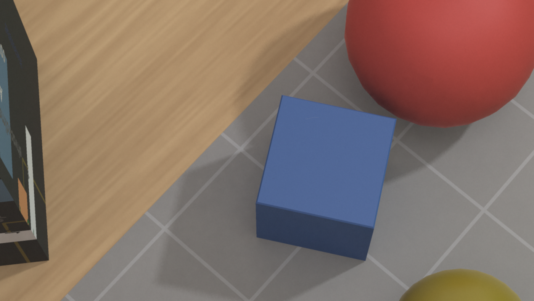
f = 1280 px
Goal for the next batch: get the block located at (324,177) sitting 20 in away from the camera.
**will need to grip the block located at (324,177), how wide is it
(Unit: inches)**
2 in

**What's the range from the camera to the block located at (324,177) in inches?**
19 in

